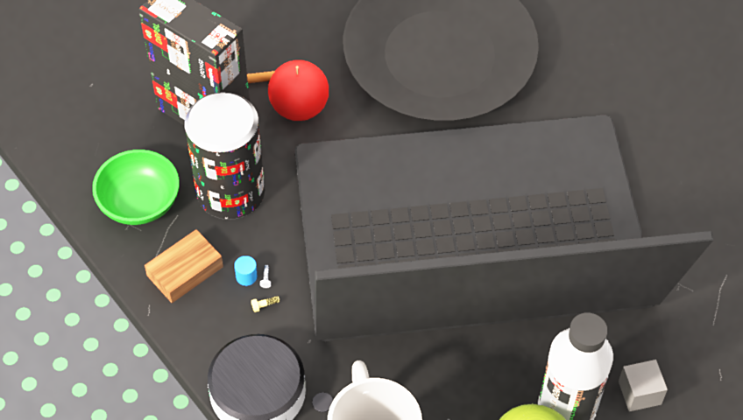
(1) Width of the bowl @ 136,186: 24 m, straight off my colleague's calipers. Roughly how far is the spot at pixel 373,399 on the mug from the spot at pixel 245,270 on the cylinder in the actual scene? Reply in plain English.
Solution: That's roughly 0.2 m.
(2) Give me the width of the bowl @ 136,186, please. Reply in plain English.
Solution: Roughly 0.08 m. The 24 m figure must have the wrong number or unit.
